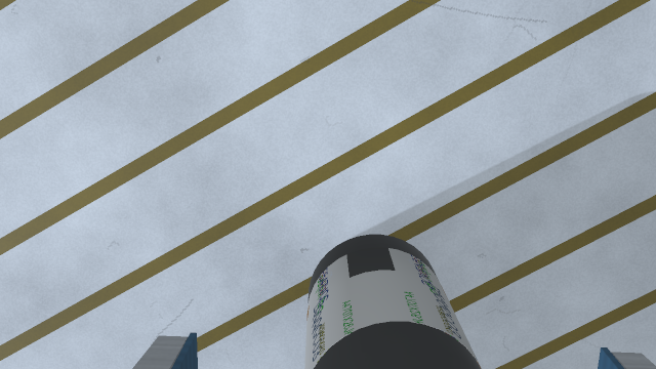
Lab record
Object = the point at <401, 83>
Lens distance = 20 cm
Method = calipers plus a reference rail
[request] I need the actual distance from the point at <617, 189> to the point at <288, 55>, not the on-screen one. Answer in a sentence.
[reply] I get 12.5 cm.
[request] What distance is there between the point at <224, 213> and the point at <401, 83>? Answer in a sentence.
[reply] I get 7.6 cm.
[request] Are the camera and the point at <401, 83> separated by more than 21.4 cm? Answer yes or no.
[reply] No.
